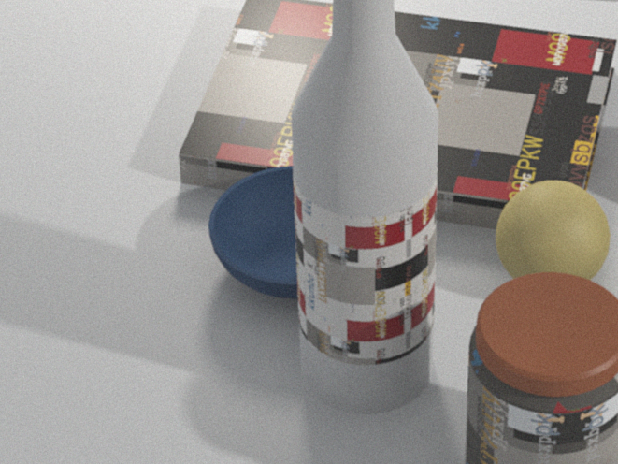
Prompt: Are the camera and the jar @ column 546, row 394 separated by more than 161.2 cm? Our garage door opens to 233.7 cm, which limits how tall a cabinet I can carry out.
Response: No.

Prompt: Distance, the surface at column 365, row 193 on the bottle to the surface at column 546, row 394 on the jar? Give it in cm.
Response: 13.7 cm.

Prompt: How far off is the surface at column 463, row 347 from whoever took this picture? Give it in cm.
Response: 127 cm.

